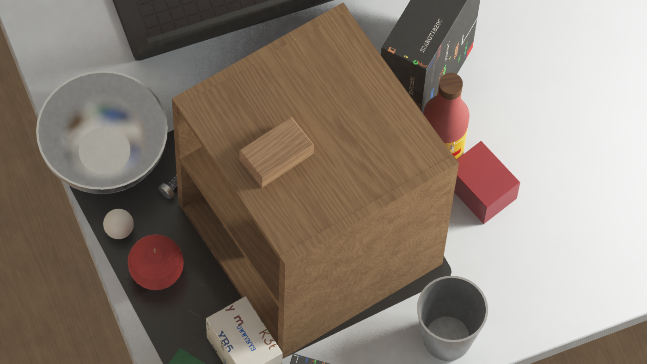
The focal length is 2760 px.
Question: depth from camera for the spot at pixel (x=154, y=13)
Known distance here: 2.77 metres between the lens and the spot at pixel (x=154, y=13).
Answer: 2.77 metres

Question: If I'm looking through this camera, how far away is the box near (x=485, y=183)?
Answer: around 2.67 metres

